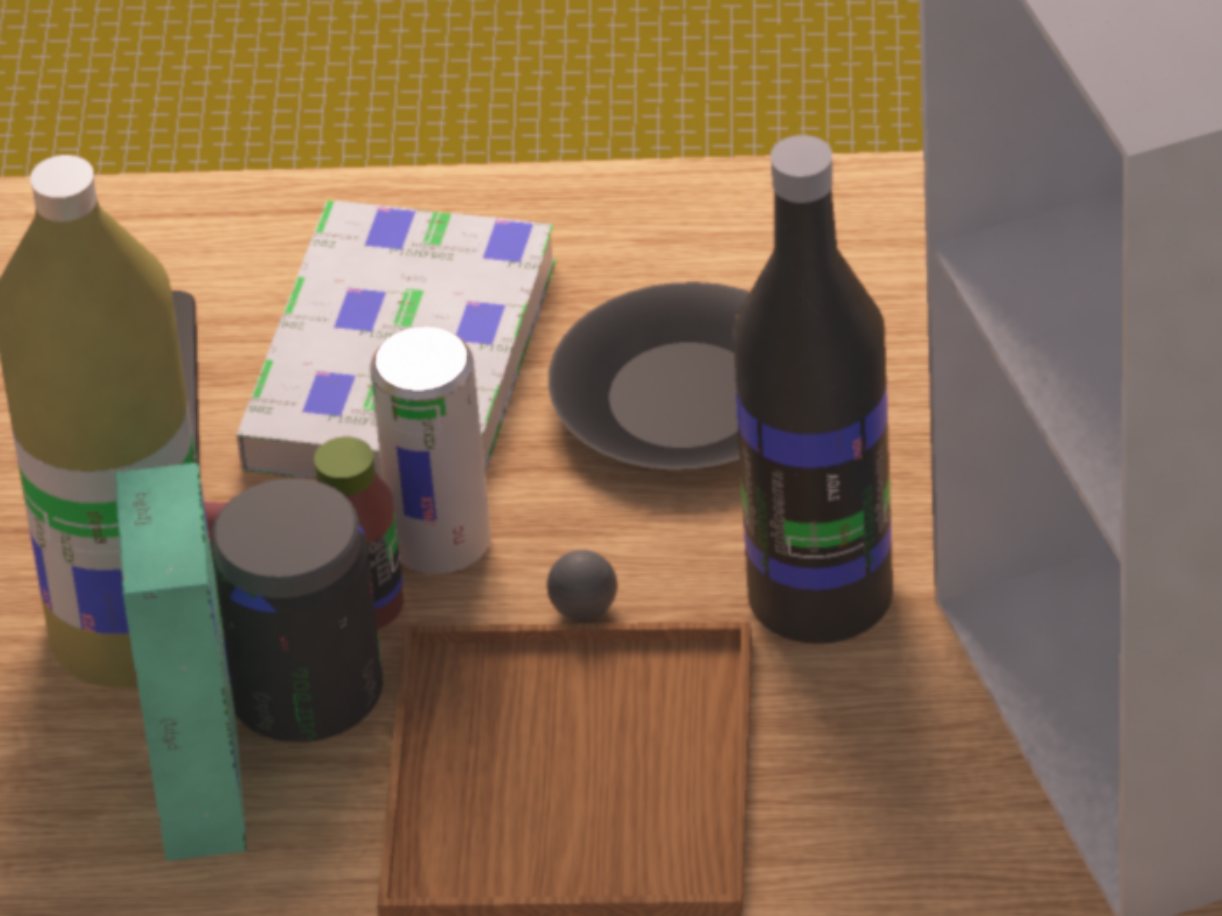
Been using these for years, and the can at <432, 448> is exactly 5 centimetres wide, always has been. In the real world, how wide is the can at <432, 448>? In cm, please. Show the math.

Physical size = 5.0 cm, as given
So the width is 5.0 cm.
